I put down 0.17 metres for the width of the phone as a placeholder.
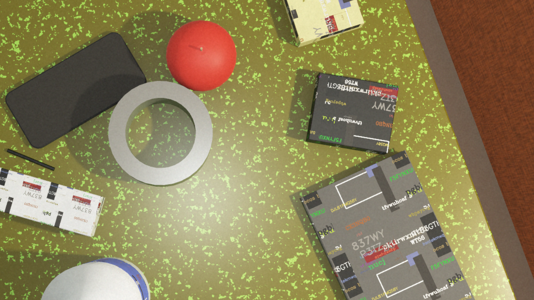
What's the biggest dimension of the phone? 0.15 metres
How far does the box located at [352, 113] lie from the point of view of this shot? 1.1 metres
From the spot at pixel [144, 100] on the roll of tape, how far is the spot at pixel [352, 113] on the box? 0.23 metres
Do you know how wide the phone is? 0.07 metres
